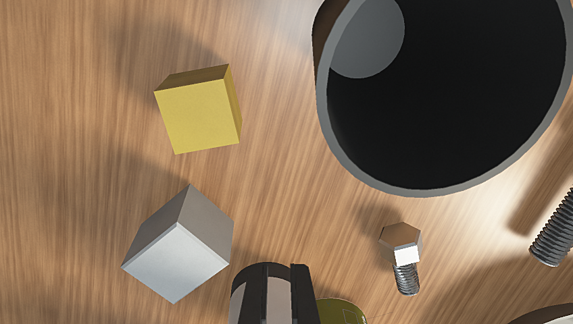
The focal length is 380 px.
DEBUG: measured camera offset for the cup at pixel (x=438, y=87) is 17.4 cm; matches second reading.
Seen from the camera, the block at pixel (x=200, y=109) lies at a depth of 19.3 cm.
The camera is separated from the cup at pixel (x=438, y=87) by 17.4 cm.
